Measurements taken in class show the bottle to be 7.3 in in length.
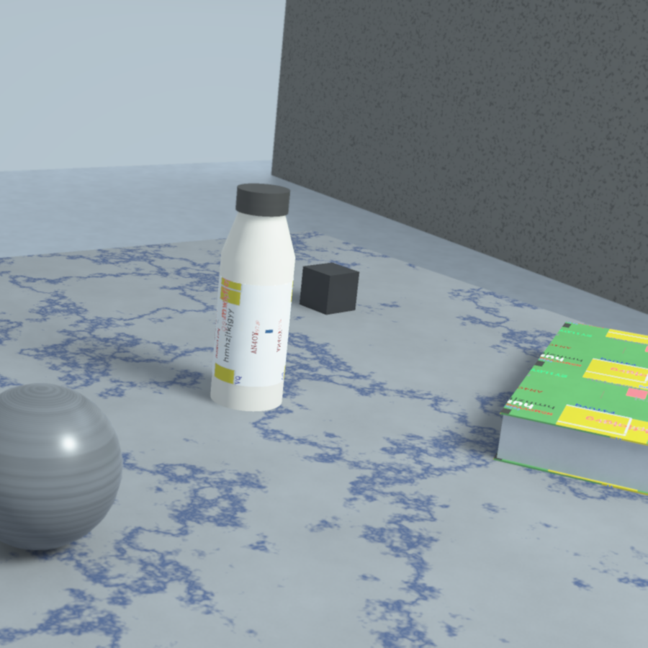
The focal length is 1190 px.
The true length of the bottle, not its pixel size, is 7.3 in.
